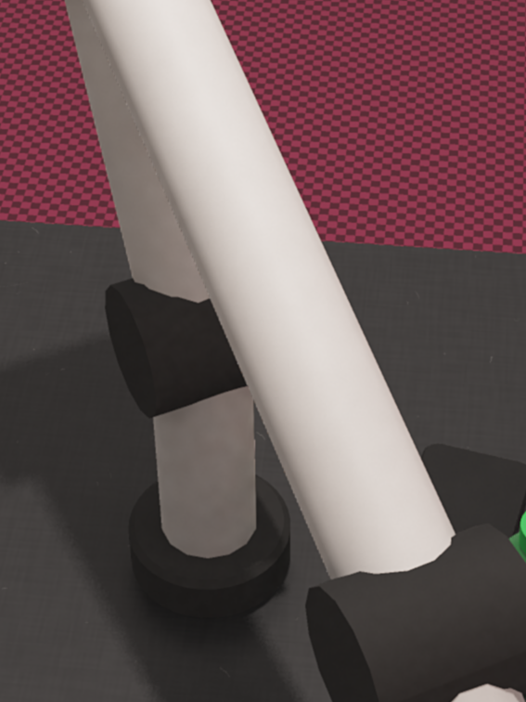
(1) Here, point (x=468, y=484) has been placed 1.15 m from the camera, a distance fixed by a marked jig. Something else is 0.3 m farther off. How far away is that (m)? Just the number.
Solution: 1.45
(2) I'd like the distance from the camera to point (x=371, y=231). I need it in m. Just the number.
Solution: 2.621
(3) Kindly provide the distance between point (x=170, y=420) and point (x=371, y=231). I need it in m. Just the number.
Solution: 1.645
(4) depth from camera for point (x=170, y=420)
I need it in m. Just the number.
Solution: 1.003
